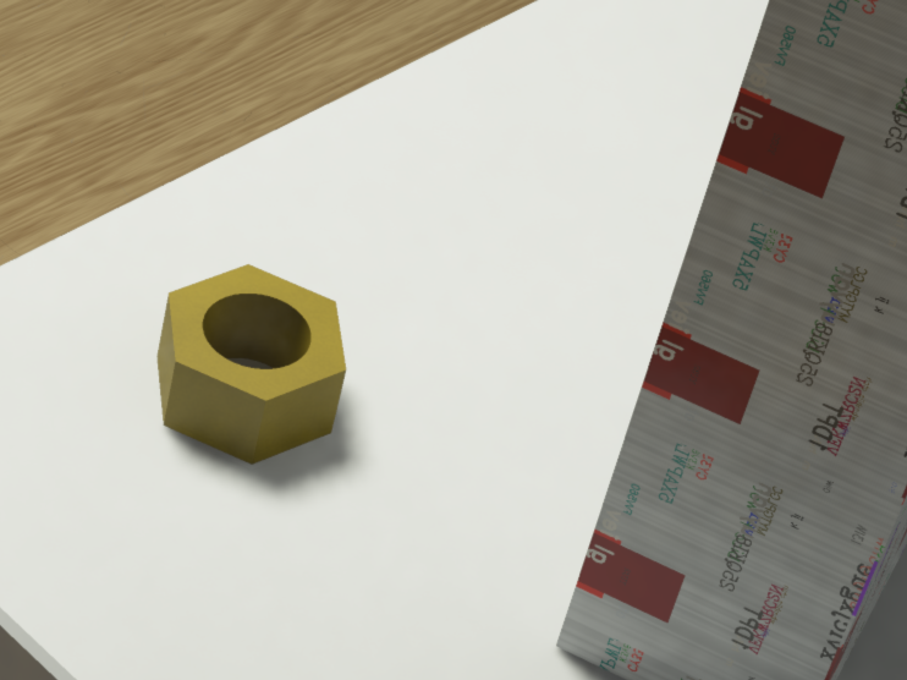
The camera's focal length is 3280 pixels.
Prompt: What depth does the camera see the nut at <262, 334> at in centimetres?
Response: 75

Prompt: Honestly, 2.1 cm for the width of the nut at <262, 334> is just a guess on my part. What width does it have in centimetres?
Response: 4.2

